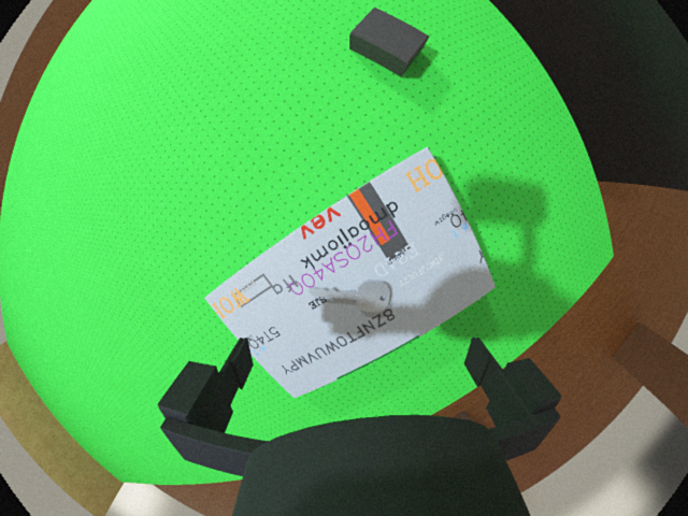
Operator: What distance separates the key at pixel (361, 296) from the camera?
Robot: 16.3 centimeters
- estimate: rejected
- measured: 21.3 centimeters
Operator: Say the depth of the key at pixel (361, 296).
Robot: 21.3 centimeters
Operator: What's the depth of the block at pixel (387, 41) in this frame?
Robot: 17 centimeters
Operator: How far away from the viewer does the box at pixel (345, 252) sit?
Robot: 20.8 centimeters
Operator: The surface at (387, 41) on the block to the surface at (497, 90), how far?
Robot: 14.2 centimeters
